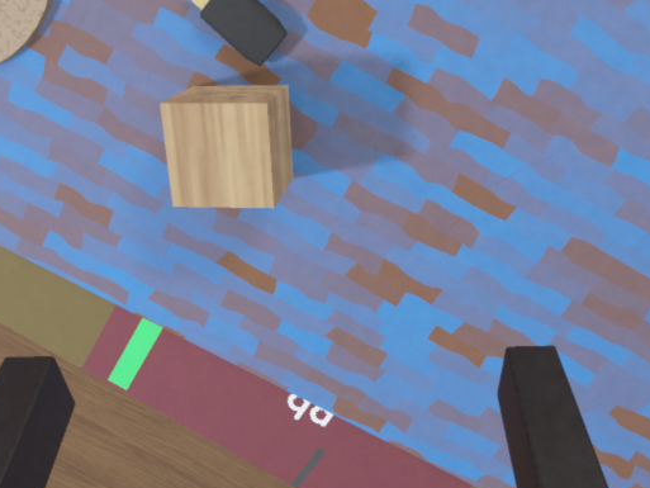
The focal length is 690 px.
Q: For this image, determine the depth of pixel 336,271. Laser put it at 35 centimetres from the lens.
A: No need to estimate: it's 35 centimetres.
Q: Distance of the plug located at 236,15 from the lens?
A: That's 30.1 centimetres.
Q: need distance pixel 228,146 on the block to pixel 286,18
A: I get 6.7 centimetres.
